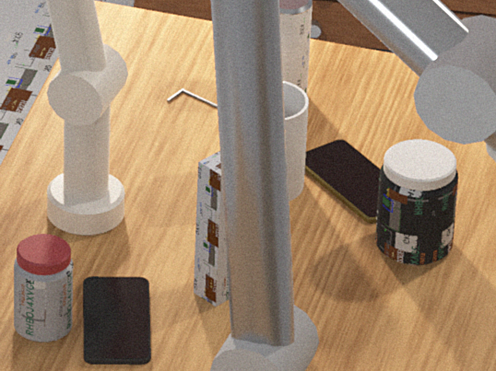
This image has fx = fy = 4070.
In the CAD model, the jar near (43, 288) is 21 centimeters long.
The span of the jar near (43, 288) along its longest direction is 21 centimeters.
